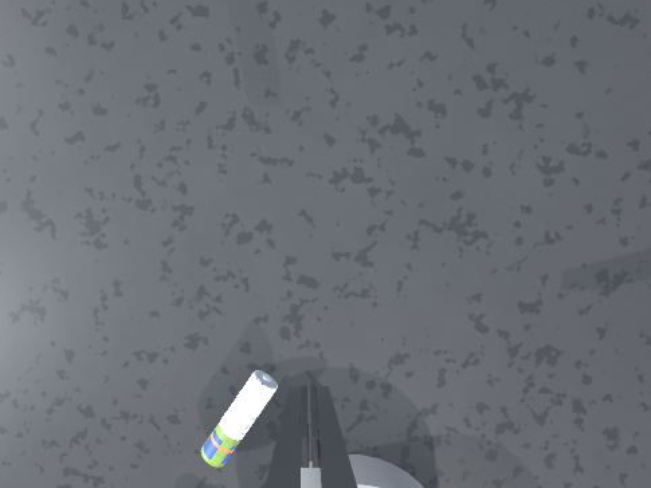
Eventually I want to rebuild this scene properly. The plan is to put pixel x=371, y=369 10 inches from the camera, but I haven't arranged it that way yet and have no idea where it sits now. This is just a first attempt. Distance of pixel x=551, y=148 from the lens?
Depth: 8 inches.
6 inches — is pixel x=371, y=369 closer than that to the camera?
No.
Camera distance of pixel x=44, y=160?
It's 8 inches away.
